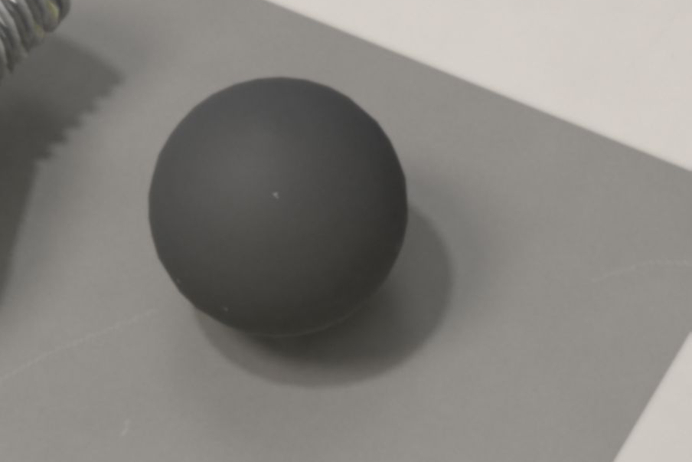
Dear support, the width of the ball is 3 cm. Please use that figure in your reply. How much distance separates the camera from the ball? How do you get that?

Actual size ≈ 3.0 cm (as stated)
Edges: (148, 206), (407, 206)
Size in the image = 407 - 148 = 259 px
Focal length ≈ 2690 px
Depth = focal length · actual size / size in the image = 2690 · 3.0 / 259 = 31.2 cm
